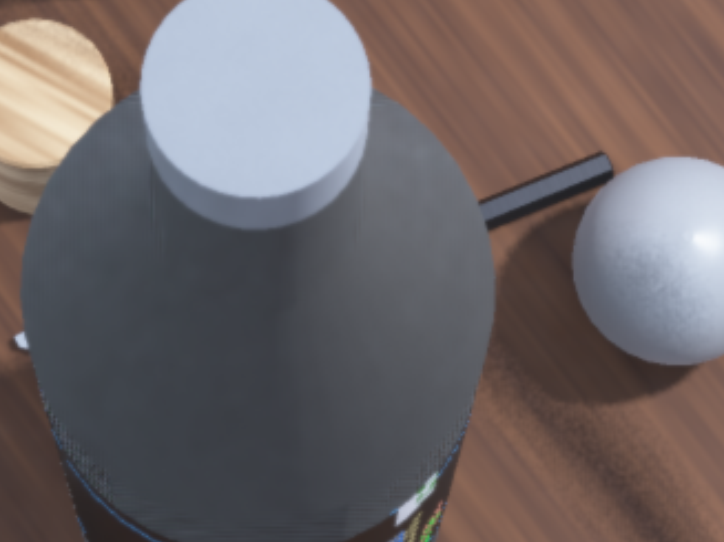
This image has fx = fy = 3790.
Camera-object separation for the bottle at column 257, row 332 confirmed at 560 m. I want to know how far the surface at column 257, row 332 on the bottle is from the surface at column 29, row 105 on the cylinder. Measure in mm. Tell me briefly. About 218 millimeters, straight-line.
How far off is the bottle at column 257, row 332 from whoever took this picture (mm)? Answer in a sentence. 560 m can't be right. It looks like about 556 millimeters.
